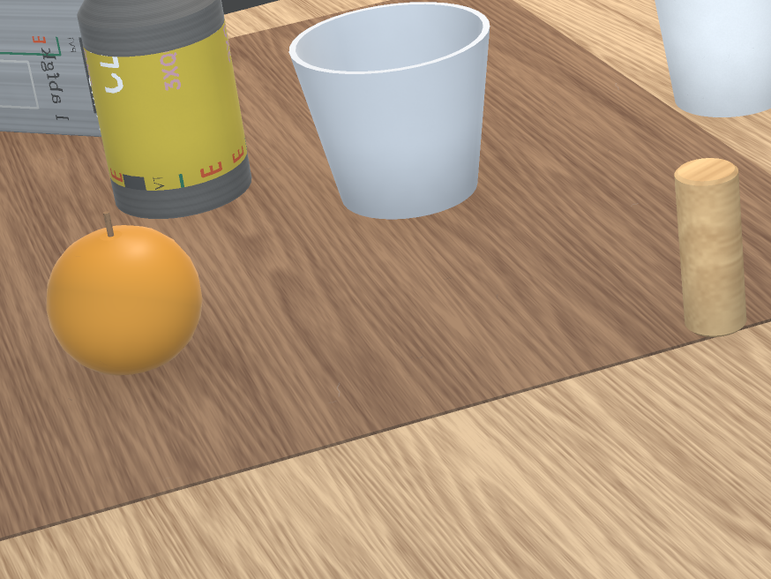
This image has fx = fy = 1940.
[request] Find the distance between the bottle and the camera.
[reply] 88.9 cm, roughly.
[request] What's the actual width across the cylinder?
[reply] Probably around 2.3 cm.
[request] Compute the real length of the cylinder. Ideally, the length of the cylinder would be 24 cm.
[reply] It comes to about 6.9 cm.
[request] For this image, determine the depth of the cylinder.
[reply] The depth is 72.4 cm.
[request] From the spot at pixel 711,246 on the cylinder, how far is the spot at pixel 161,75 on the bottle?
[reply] roughly 28.4 cm
